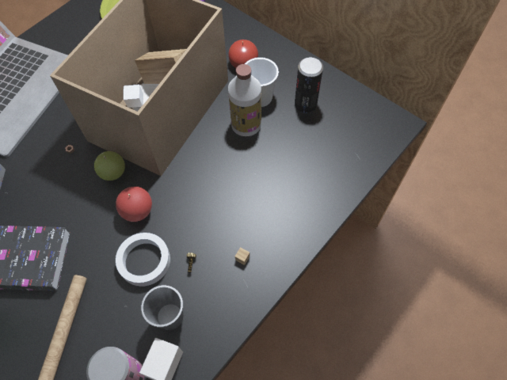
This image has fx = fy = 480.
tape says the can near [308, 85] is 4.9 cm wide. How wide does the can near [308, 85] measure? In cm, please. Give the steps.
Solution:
Real size ≈ 4.9 cm (given)
There's nothing to calculate: the width is 4.9 cm.
